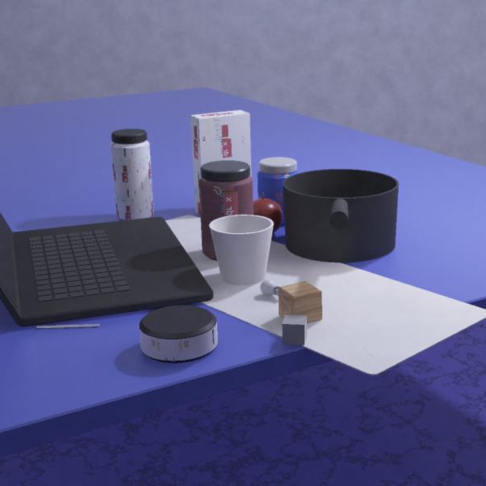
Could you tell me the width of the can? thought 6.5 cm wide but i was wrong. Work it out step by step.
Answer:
Depth ≈ 92.6 cm
Opposite edges: (139, 334), (216, 334)
Size in pixels = 216 - 139 = 77 px
Focal length ≈ 850 px
Physical size = depth * size in pixels / focal length = 92.6 * 77 / 850 = 8.4 cm
